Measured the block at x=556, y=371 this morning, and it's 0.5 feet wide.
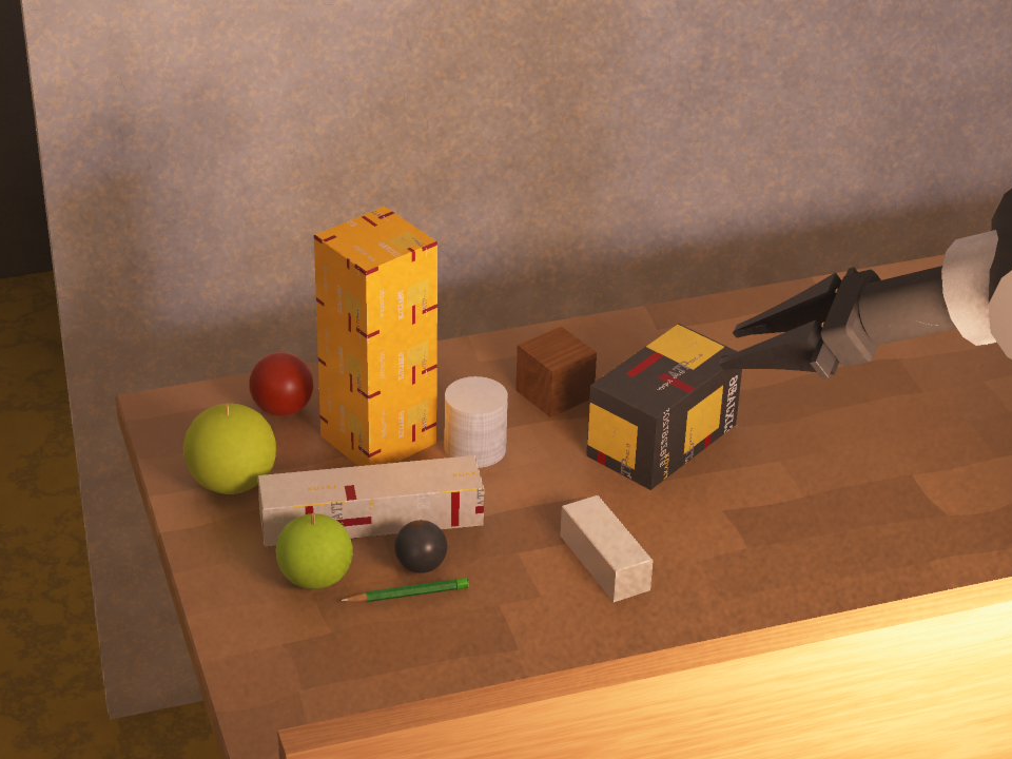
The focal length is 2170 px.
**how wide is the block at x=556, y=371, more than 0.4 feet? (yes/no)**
Yes.

